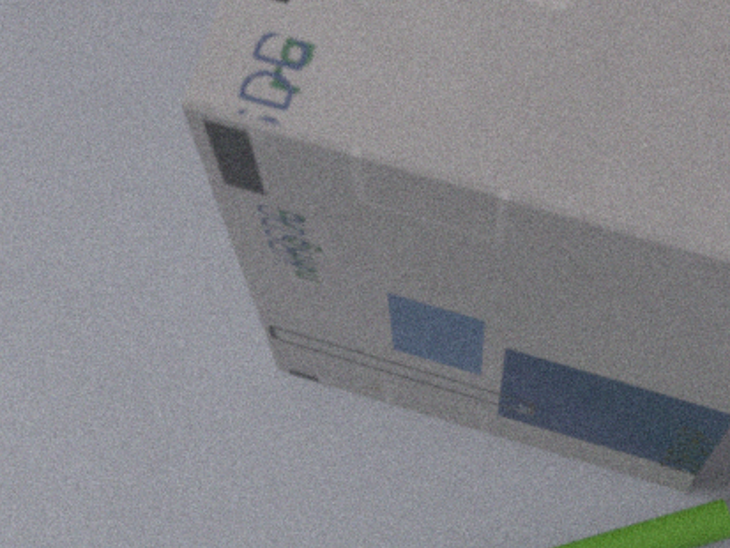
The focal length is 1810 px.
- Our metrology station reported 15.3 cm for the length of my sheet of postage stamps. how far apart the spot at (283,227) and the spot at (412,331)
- about 4 cm
